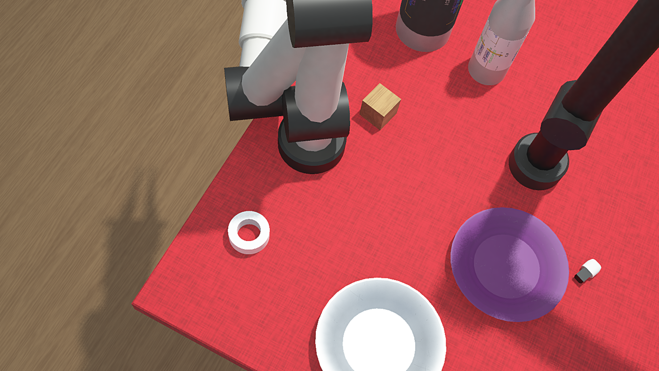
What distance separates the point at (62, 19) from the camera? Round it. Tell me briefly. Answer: 195 cm, roughly.
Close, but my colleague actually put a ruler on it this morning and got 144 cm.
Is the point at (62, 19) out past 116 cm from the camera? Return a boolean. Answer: True
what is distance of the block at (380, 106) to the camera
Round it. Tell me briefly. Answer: The depth is 77 cm.
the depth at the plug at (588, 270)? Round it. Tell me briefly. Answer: It's 73 cm away.
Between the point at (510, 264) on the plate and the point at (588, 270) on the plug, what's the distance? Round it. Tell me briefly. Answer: Straight line: 8 cm.
